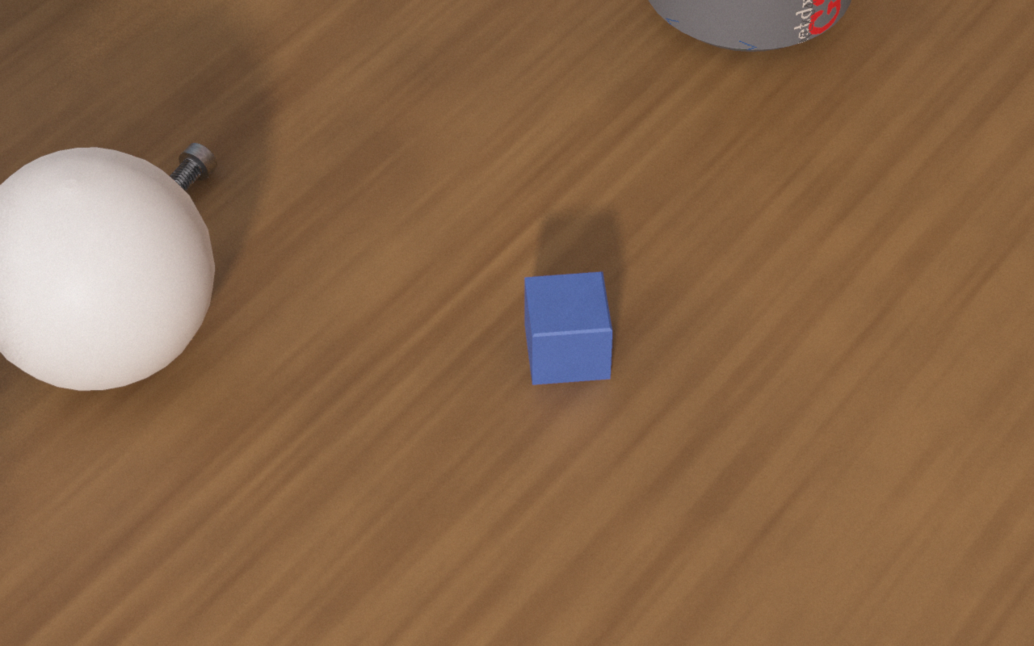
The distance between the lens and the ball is 43.9 cm.
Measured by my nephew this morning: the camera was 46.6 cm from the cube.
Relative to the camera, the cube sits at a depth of 46.6 cm.
